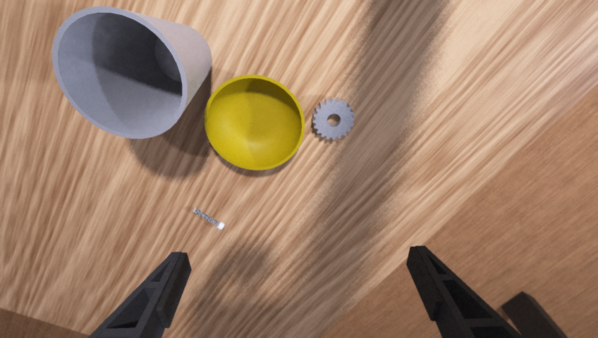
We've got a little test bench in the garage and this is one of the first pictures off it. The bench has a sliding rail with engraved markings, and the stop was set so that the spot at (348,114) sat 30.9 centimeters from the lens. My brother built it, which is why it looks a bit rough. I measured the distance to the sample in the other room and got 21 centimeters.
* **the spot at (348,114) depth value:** 30.9 centimeters.
